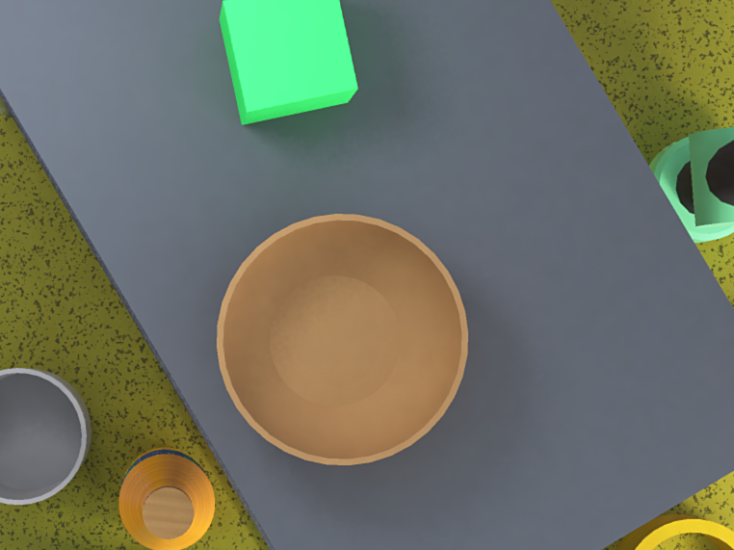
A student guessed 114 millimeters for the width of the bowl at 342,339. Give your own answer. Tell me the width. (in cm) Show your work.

Distance: about 102.7 cm
Edge pixels: (217, 339), (467, 339)
Apparent size = 467 - 217 = 250 px
Focal length: about 2150 px
True size = distance * apparent size / focal length = 102.7 * 250 / 2150 = 11.9 cm
